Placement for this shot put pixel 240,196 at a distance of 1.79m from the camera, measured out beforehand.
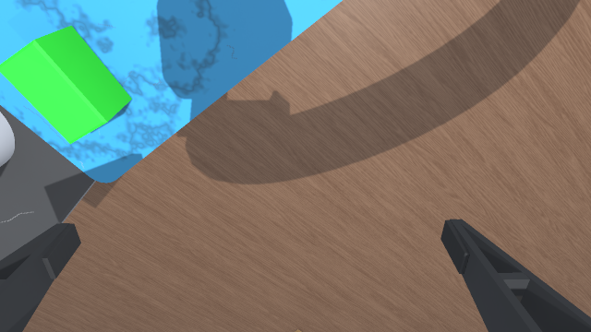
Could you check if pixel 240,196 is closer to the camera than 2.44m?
yes
